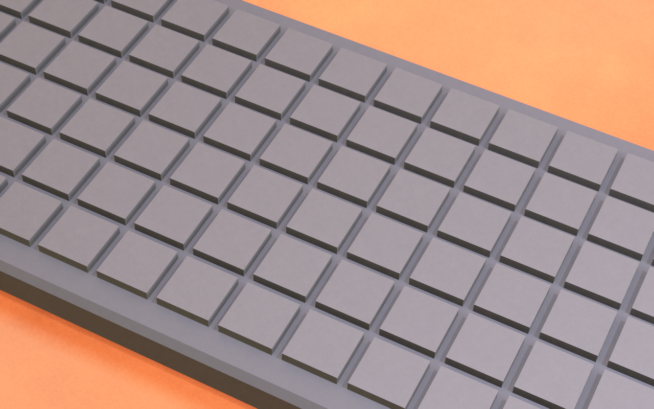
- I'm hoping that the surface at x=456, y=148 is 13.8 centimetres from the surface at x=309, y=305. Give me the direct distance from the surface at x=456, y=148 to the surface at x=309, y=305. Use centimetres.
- approx. 7.1 centimetres
